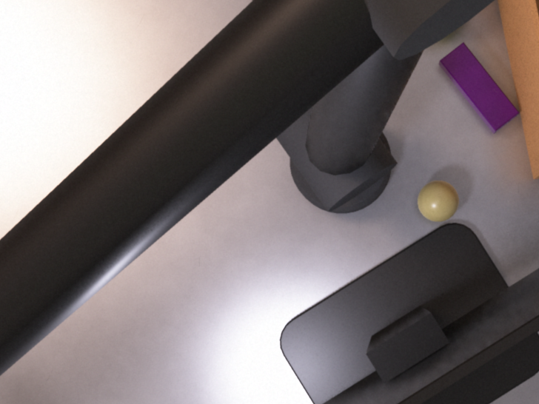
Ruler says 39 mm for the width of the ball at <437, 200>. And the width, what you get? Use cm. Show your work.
Real span = 3.9 cm, as given
Answer: 3.9 cm
